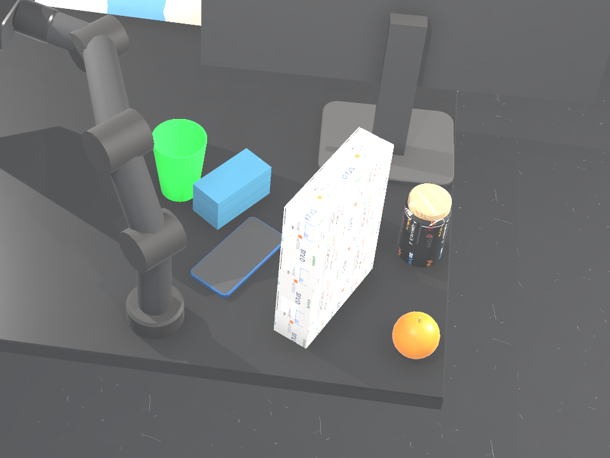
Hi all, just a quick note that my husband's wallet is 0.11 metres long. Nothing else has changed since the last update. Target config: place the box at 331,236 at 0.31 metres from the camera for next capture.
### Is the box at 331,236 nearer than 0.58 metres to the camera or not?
no

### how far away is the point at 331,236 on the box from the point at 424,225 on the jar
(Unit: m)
about 0.23 metres

